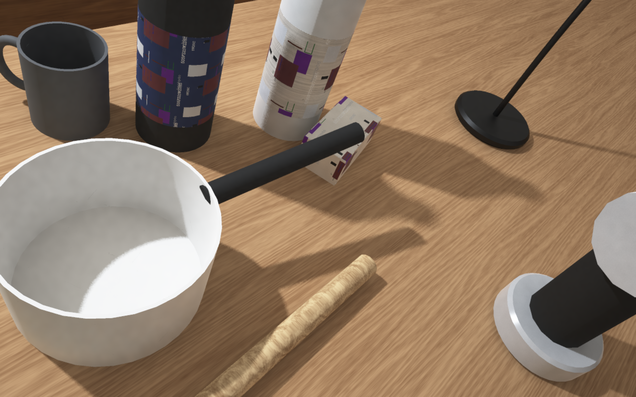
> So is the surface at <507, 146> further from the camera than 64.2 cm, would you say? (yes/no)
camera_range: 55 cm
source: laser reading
no
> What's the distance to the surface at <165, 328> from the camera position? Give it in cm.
The camera sees the surface at <165, 328> at a depth of 27.8 cm.
